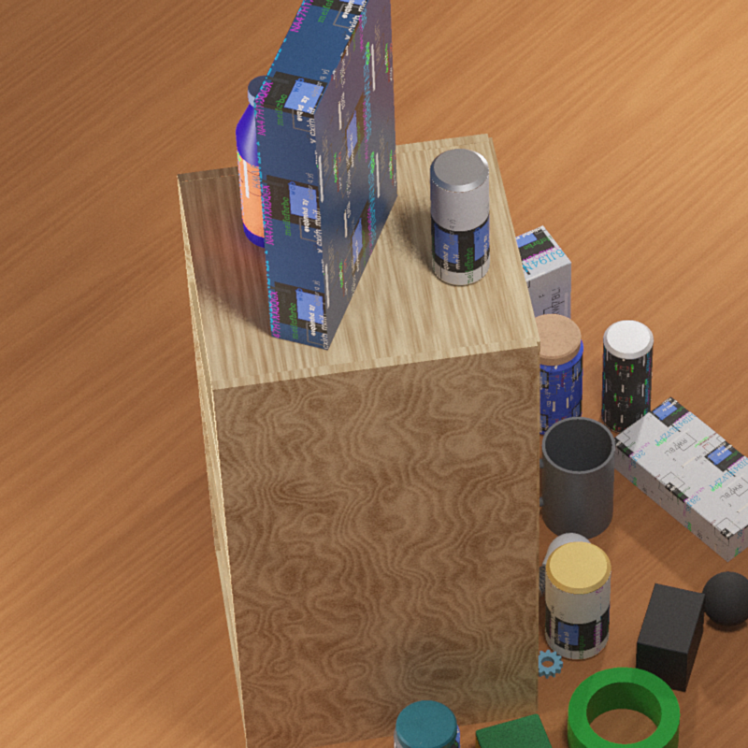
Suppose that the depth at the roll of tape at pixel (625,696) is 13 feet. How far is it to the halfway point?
6.5 feet.
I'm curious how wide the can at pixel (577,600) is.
0.2 feet.
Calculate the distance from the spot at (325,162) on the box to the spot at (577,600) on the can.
2.5 feet.
